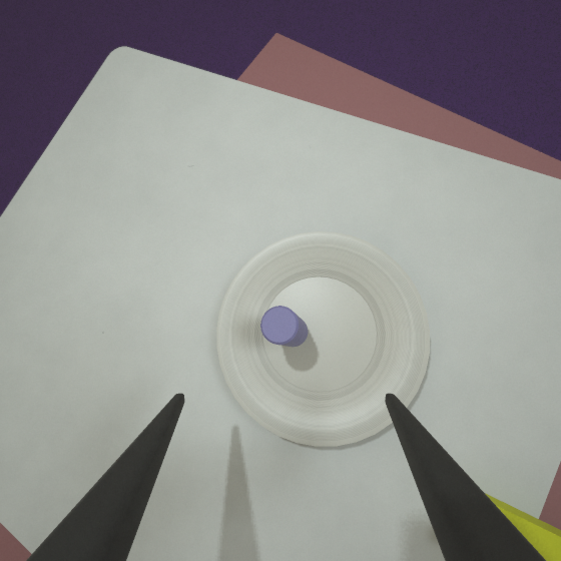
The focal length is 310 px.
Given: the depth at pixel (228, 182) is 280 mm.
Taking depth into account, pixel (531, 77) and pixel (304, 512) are 1677 mm apart.
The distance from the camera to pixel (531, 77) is 1217 mm.
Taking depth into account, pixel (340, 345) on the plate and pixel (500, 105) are 1465 mm apart.
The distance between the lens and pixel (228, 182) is 280 mm.
